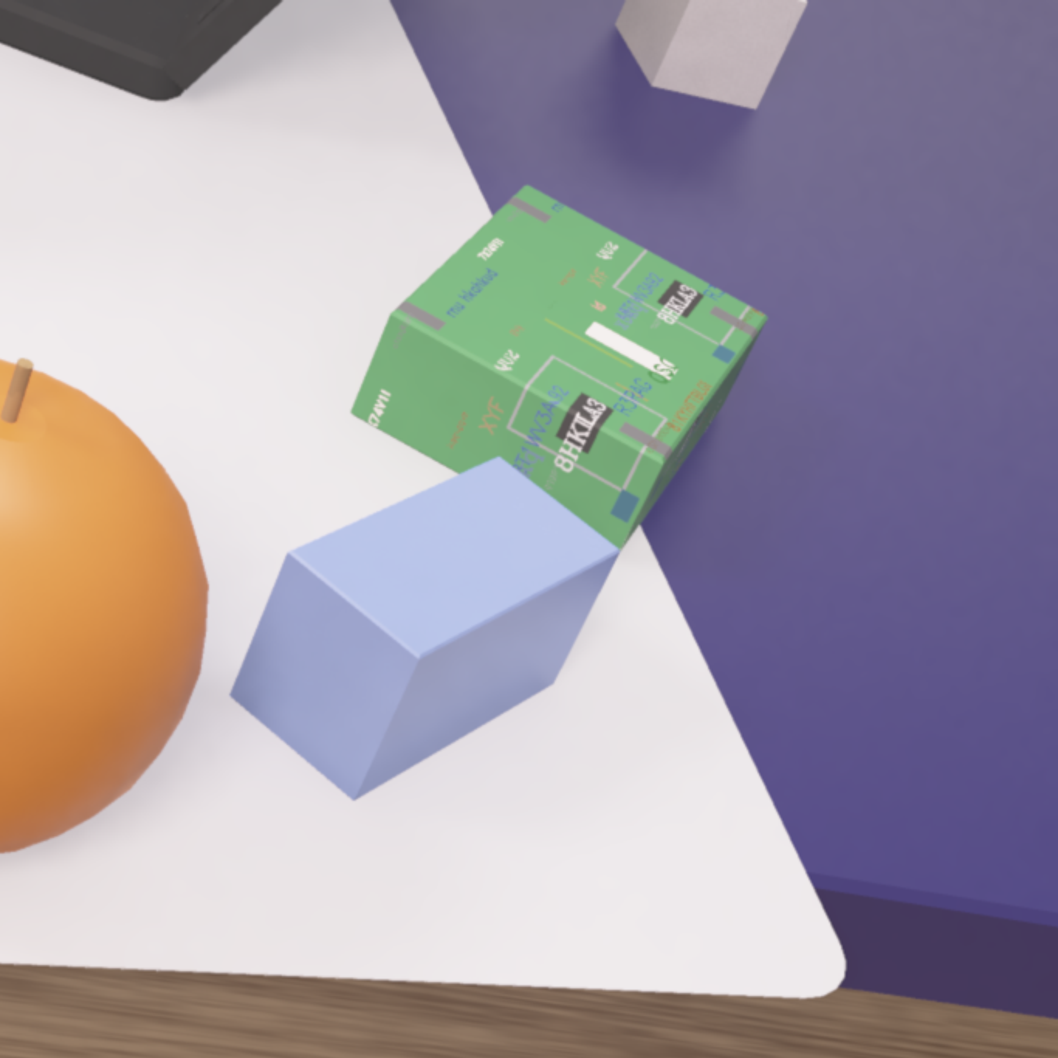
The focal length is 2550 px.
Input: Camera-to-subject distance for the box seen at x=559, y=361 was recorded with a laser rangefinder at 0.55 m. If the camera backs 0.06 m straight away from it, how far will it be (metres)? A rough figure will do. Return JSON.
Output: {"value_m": 0.61}
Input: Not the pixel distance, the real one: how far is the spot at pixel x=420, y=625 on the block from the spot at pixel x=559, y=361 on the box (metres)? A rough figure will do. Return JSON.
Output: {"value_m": 0.12}
